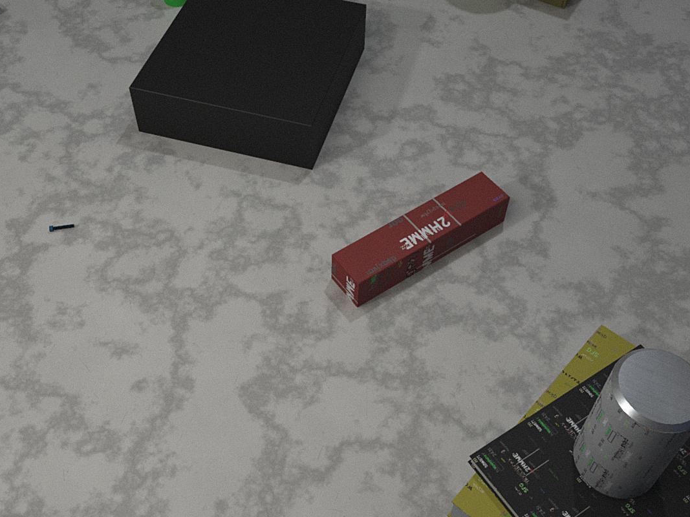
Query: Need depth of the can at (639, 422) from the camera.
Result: 58.5 centimetres
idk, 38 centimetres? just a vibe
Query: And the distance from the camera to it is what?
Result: 58.5 centimetres
